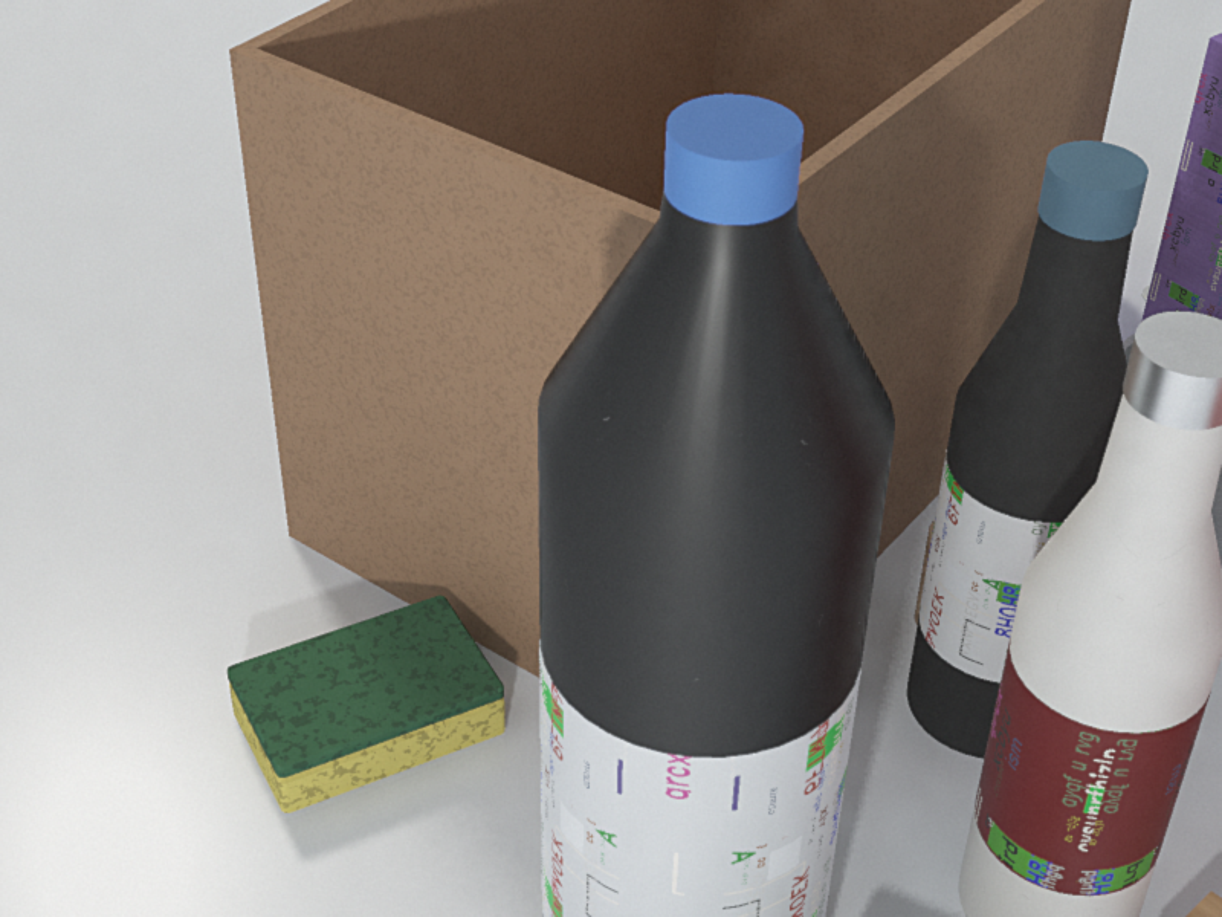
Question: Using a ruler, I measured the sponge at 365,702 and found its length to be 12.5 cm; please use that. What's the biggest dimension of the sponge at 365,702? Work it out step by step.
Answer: Physical span ≈ 12.5 cm (your figure)
No estimate is needed, so the answer is 12.5 cm.
